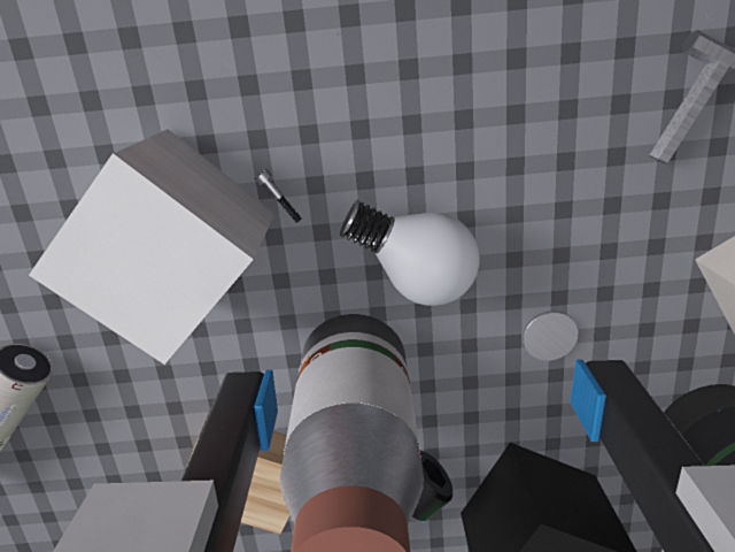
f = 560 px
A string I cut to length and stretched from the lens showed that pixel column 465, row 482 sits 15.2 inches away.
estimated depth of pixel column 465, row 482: 15.2 inches
